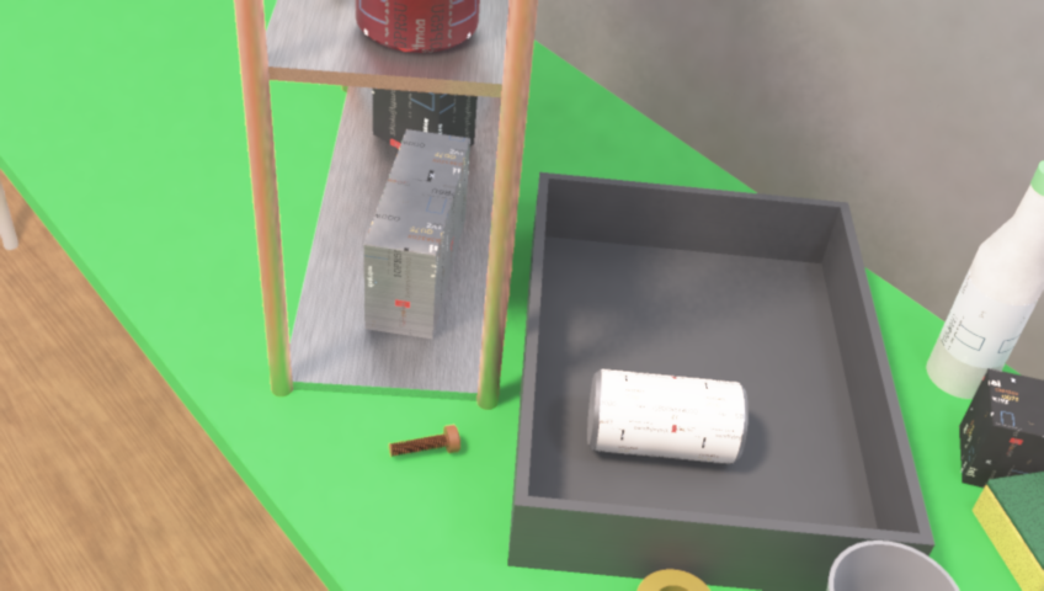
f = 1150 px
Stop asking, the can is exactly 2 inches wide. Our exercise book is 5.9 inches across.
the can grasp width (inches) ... 2
